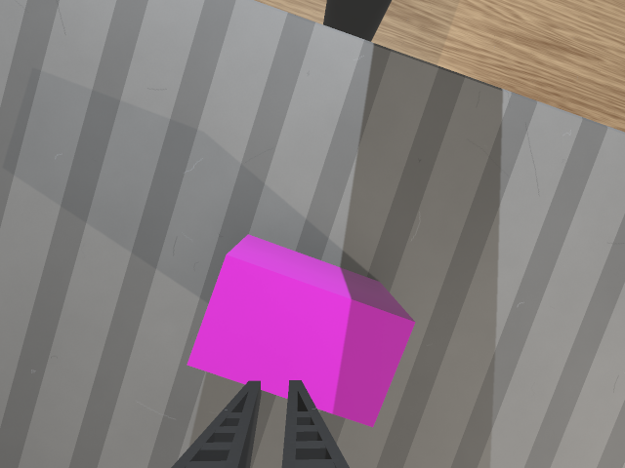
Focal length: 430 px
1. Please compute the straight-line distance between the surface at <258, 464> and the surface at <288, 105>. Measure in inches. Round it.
roughly 9 in
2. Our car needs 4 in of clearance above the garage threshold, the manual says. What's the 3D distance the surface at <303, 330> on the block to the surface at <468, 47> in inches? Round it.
Looks like 41 in.
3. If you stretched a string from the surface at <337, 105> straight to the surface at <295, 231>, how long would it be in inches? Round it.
Looks like 3 in.
